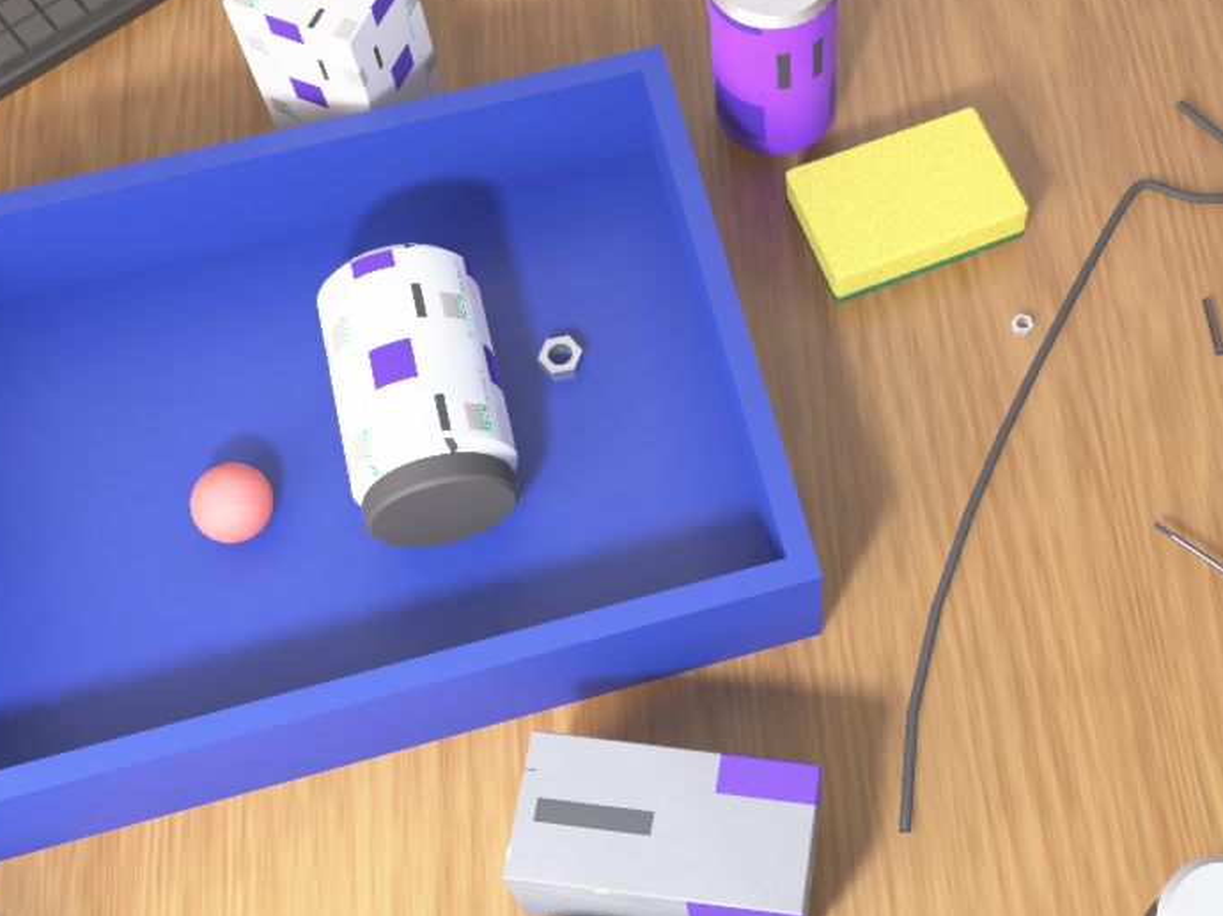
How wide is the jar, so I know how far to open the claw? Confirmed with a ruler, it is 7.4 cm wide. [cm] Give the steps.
Real size = 7.4 cm (as stated)
So the width is 7.4 cm.
